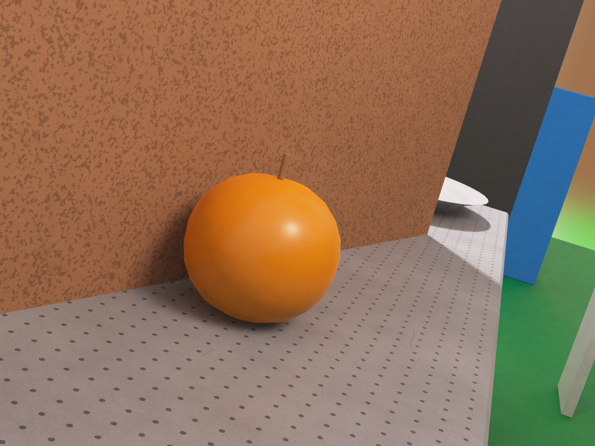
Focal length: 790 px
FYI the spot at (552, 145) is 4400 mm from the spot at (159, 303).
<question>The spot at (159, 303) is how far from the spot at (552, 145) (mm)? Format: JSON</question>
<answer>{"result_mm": 4400}</answer>
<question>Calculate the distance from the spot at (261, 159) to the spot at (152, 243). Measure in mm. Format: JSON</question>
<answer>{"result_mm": 89}</answer>
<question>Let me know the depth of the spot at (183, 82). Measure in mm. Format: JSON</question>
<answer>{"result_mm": 386}</answer>
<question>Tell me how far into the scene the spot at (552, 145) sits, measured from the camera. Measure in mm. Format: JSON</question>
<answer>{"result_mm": 4501}</answer>
